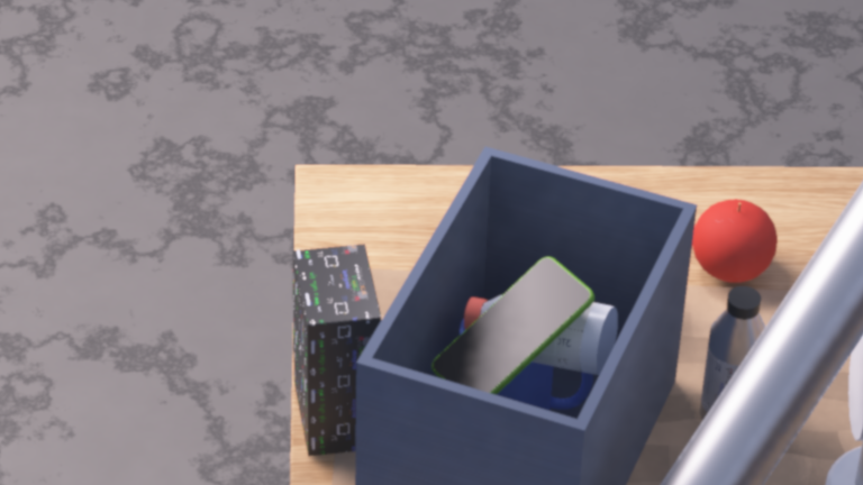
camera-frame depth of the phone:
2.5 meters
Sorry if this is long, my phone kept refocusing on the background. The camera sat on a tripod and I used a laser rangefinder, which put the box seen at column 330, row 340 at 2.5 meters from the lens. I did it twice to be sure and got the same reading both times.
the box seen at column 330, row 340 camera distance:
2.5 meters
